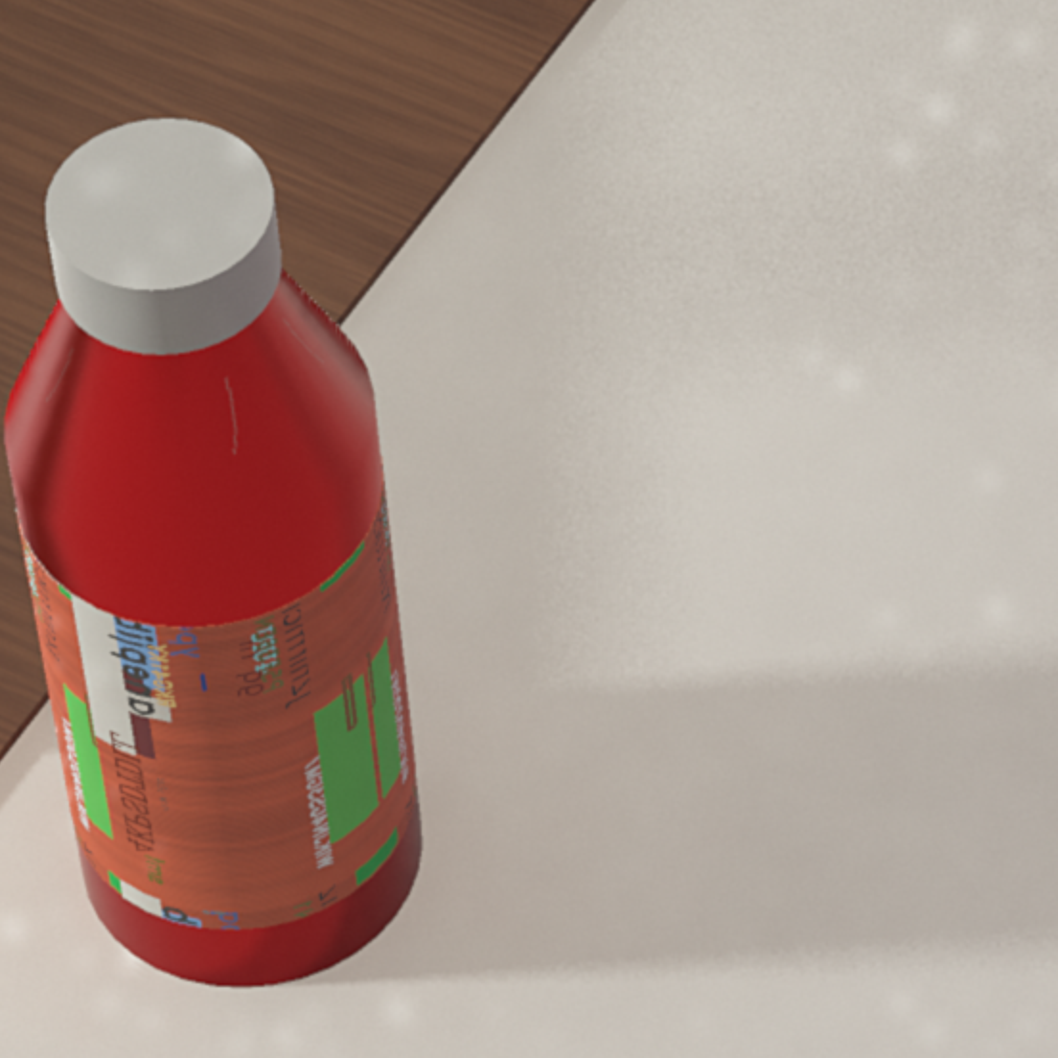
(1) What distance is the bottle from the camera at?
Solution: 0.904 m
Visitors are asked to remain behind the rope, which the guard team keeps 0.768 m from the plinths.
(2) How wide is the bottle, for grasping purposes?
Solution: 0.05 m
